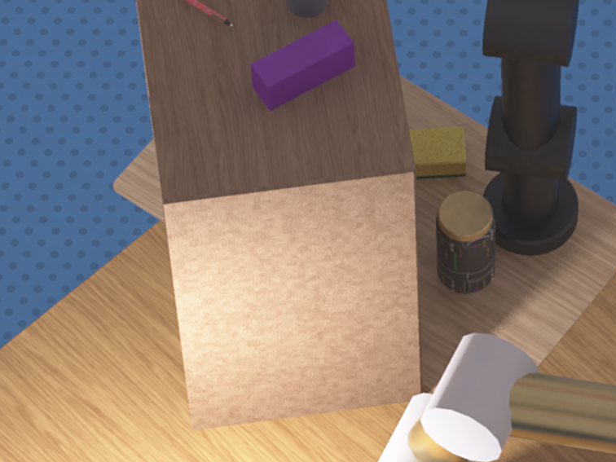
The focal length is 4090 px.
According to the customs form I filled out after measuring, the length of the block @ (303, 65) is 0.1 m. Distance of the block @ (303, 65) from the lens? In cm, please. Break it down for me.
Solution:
Real size ≈ 10.0 cm, as given
Endpoints: (255, 90), (351, 39)
Size in the image = sqrt((351 - 255)^2 + (90 - 39)^2) = 109 px
Depth = focal length * real size / size in the image = 4090 * 10.0 / 109 = 375.2 cm
